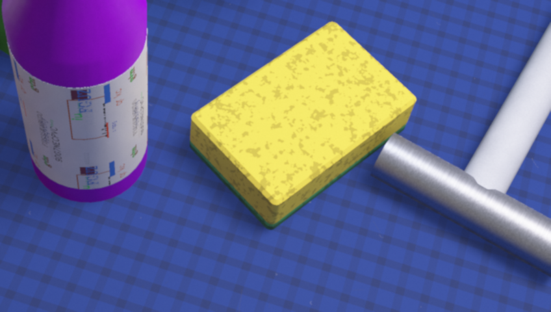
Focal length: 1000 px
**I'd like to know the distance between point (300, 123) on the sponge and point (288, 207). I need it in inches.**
1.8 inches

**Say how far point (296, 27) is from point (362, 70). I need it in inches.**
2.7 inches

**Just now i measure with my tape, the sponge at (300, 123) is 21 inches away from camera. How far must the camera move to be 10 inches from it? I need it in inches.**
11 inches

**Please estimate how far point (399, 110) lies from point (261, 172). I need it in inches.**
3.4 inches

